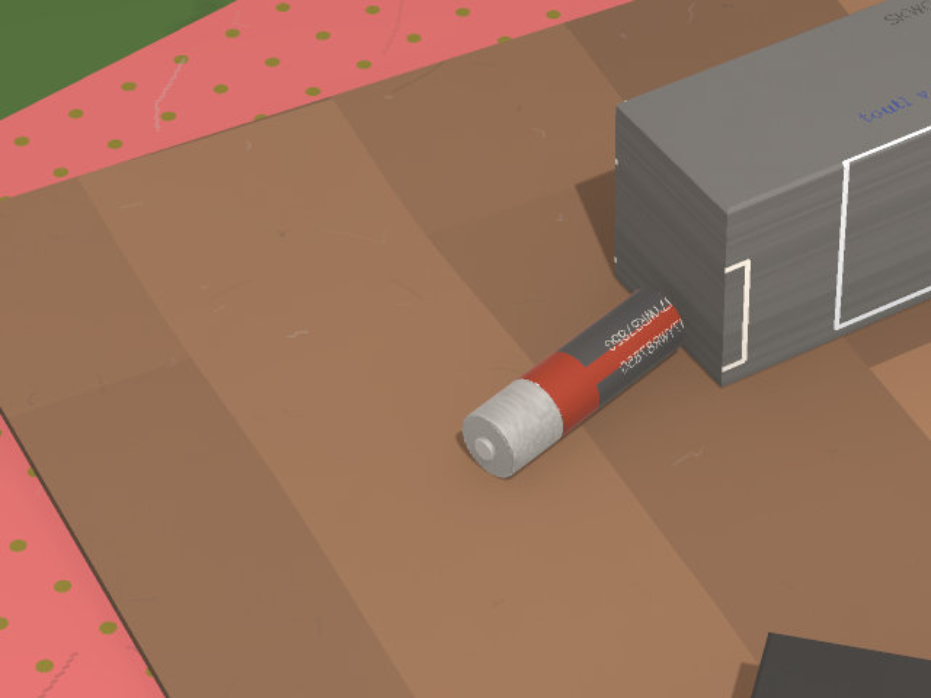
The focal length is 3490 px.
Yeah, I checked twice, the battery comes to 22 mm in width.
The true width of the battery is 22 mm.
